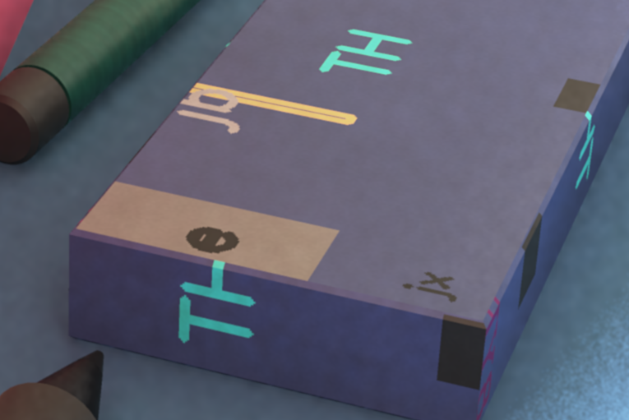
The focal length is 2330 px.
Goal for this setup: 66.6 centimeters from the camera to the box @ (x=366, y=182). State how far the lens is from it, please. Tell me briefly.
It's about 37.8 centimeters away.
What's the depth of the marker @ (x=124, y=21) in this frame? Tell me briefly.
44.2 centimeters from the camera.
